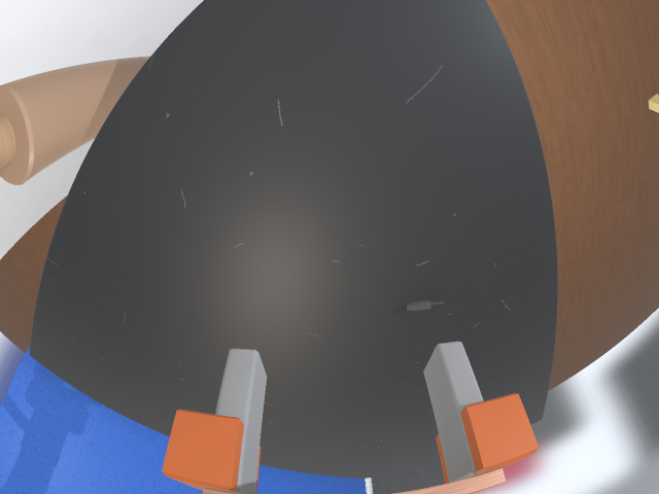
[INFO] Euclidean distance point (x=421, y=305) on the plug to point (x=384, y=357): 10.2 centimetres
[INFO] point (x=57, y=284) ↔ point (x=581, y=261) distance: 220.1 centimetres
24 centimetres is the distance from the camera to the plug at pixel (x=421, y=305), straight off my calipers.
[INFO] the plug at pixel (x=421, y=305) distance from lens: 24 centimetres
